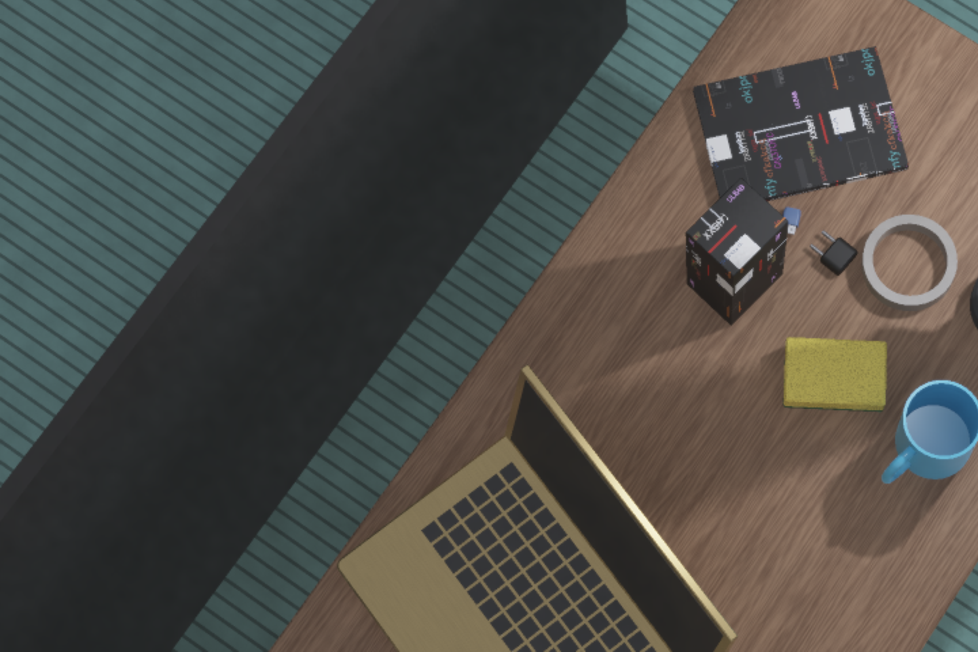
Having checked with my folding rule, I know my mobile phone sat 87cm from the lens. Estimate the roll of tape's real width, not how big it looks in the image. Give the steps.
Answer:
Depth ≈ 252.0 cm
Opposite edges: (861, 262), (956, 262)
Size in the image = 956 - 861 = 95 px
Focal length ≈ 2490 px
True size = depth × size in the image / focal length = 252.0 × 95 / 2490 = 9.6 cm
